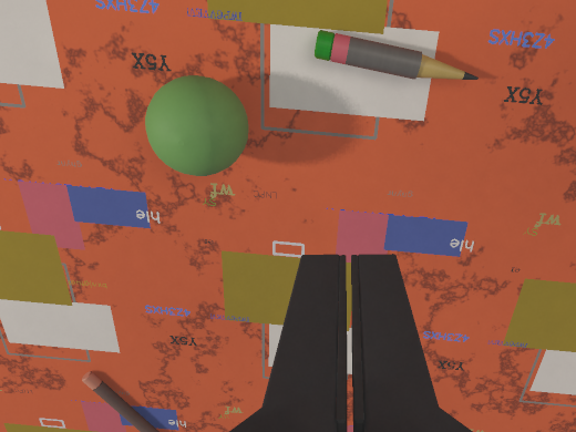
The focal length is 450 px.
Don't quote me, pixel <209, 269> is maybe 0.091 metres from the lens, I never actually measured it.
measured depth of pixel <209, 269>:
0.355 metres
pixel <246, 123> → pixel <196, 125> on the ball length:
0.033 metres
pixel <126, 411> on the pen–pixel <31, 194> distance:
0.217 metres
